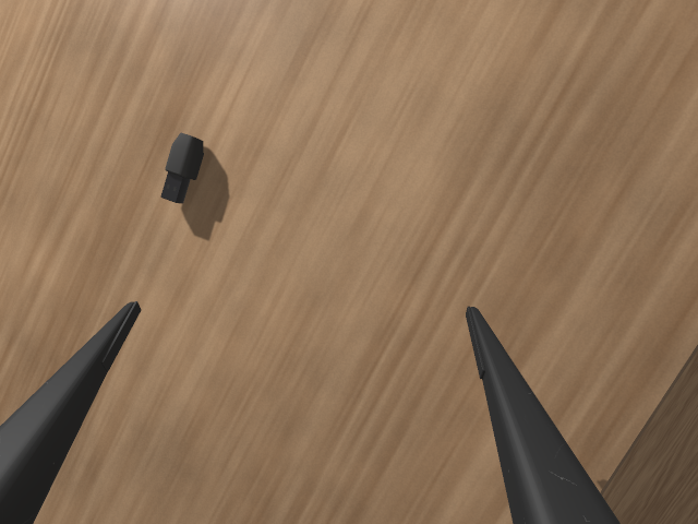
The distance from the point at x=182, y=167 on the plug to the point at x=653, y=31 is 18.9 centimeters.
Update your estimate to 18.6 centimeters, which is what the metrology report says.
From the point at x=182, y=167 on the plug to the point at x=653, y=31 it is 18.6 centimeters.
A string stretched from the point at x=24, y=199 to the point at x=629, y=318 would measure 27.8 centimeters.
